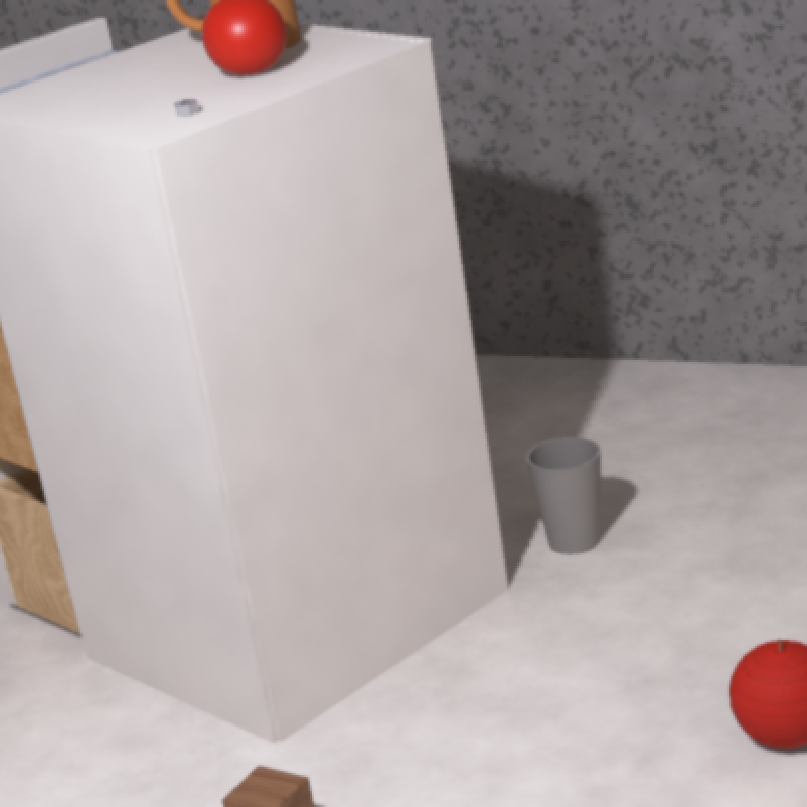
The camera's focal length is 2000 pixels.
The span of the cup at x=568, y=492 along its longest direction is 11 cm.
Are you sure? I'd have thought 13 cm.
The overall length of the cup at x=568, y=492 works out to 11 cm.
